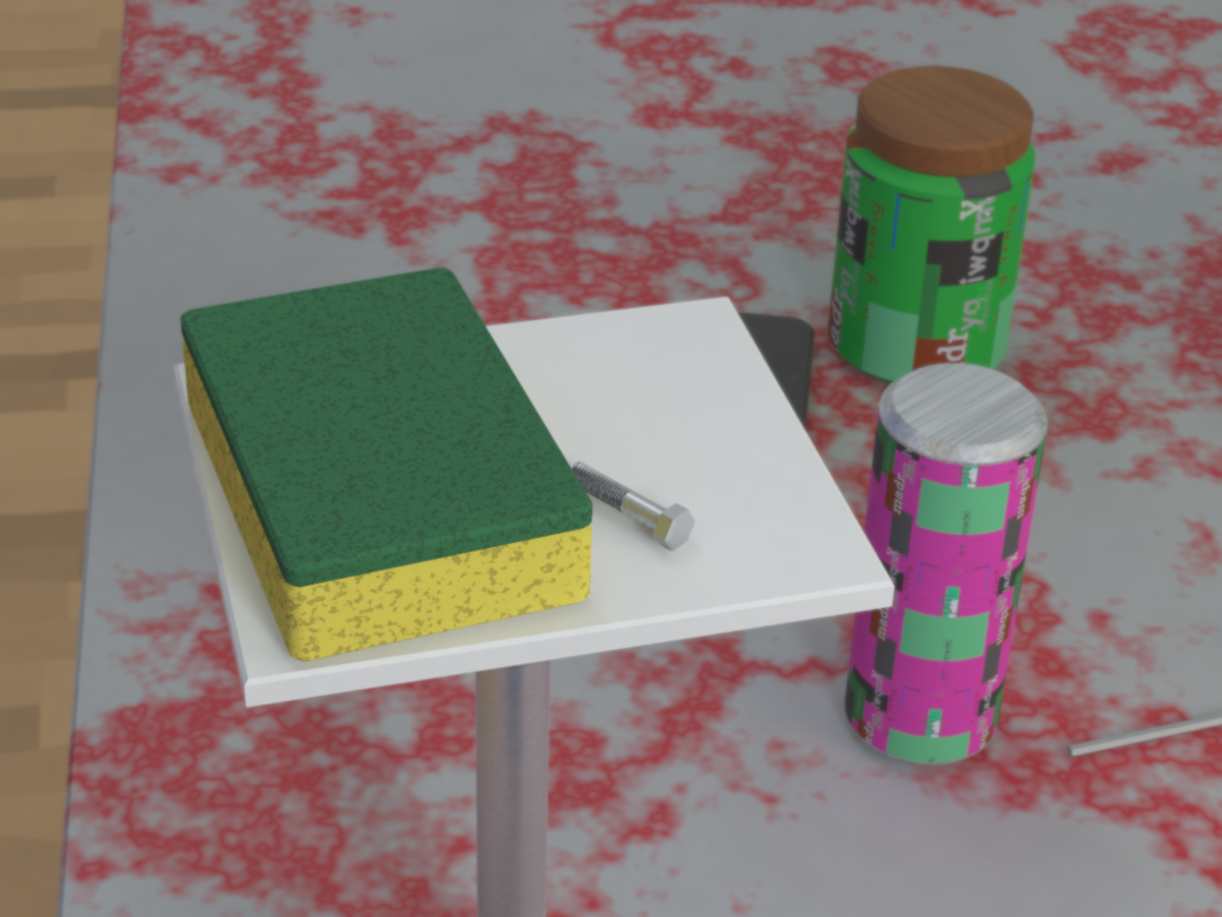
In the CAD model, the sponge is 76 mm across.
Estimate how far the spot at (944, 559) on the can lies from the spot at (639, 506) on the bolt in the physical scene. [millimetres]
221
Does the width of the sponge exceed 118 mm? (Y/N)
N
